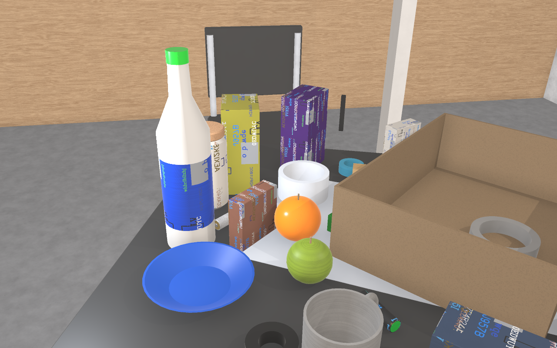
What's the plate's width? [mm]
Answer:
150
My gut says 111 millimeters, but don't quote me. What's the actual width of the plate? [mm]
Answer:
150
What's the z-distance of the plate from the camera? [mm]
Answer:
693
